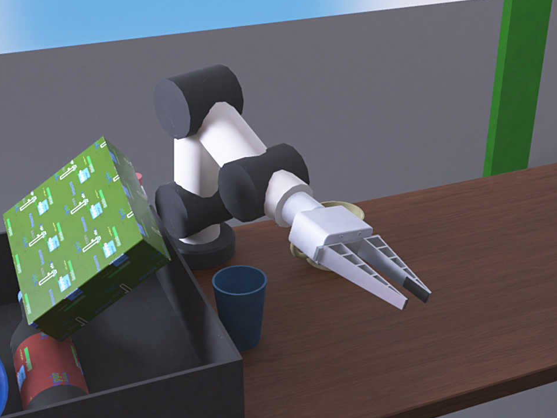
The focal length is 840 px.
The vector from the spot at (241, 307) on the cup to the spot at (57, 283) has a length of 24 cm.
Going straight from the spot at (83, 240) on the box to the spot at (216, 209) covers 32 cm.
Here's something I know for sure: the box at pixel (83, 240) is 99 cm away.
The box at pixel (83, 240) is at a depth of 99 cm.
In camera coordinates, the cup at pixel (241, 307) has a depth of 106 cm.
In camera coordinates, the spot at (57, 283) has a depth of 98 cm.
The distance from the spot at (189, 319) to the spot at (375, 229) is 42 cm.
